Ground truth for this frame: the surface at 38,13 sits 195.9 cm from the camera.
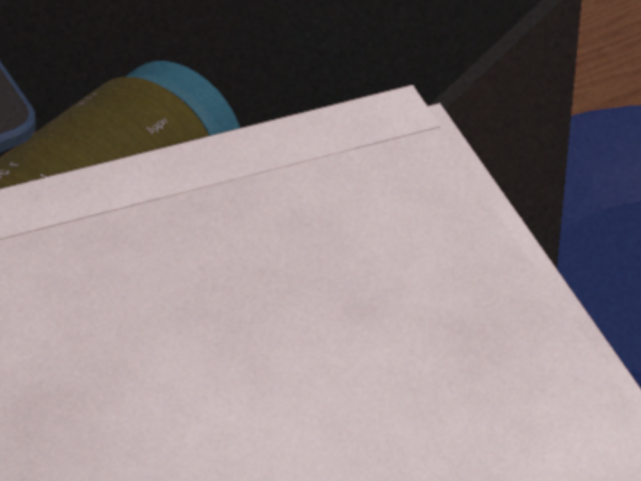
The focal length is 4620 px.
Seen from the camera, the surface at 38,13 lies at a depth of 195.9 cm.
